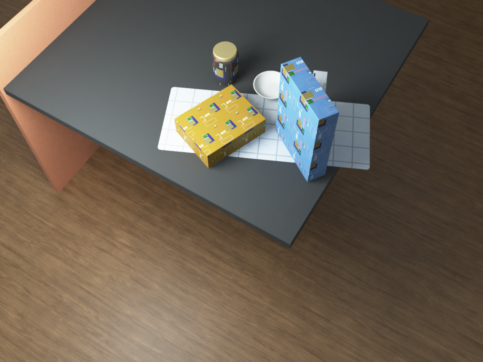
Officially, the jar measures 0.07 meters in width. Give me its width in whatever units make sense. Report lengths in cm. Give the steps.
Actual size ≈ 7.0 cm, as given
No estimate is needed, so the answer is 7.0 cm.
